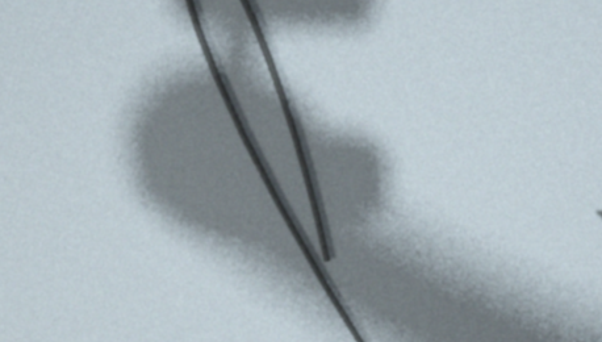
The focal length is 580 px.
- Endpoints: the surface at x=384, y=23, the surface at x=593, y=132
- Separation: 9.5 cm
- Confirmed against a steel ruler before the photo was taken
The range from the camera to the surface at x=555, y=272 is 24.5 cm.
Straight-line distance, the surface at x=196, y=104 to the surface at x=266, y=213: 6 cm.
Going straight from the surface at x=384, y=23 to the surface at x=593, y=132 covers 9.5 cm.
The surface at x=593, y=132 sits 22.4 cm from the camera.
